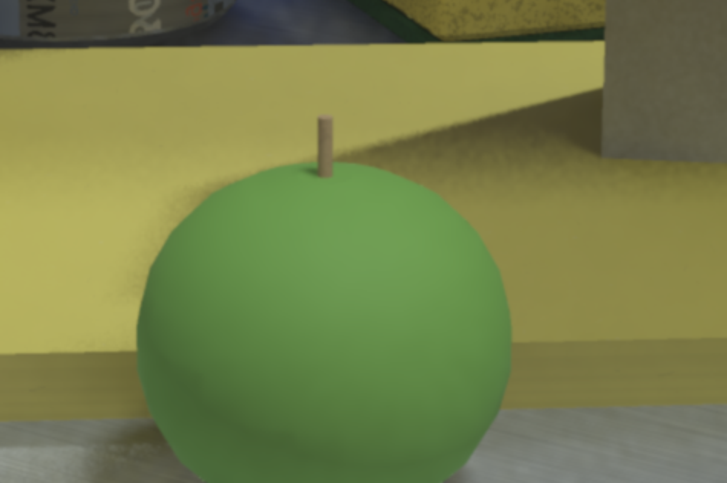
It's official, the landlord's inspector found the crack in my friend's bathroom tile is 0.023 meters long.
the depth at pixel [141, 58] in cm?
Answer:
82.8 centimeters
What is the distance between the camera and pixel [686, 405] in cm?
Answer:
66.3 centimeters
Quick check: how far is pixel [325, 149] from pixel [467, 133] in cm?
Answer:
17.9 centimeters
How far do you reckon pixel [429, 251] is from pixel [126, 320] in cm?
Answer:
9.4 centimeters
